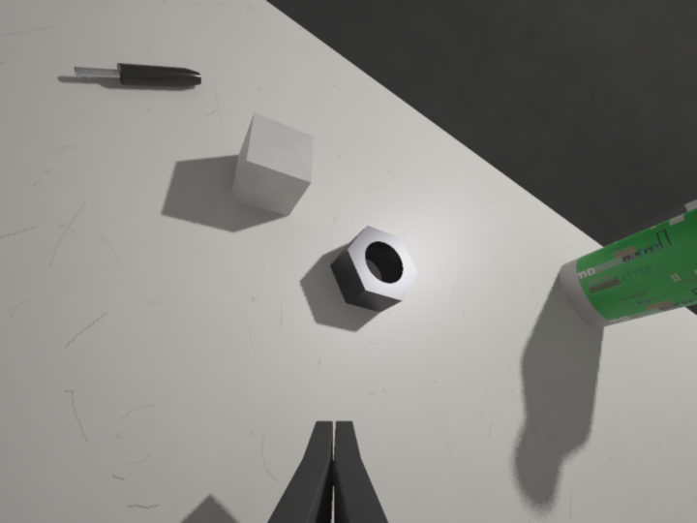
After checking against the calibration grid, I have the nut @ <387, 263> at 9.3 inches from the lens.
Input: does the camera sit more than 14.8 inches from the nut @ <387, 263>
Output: No.
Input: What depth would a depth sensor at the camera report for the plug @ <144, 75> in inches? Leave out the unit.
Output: 8.1
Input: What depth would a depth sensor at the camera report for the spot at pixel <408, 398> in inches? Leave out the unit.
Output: 8.3
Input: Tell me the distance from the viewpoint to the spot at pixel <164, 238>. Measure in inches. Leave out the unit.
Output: 7.1
